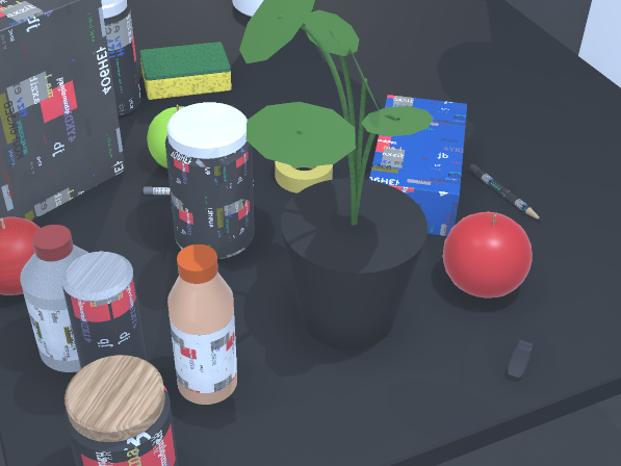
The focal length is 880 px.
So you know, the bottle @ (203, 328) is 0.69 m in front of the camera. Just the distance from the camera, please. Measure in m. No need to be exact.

0.69 m

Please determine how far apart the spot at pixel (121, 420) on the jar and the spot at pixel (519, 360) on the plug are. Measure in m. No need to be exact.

0.36 m

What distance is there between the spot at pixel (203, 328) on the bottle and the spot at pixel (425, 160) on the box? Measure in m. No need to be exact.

0.35 m

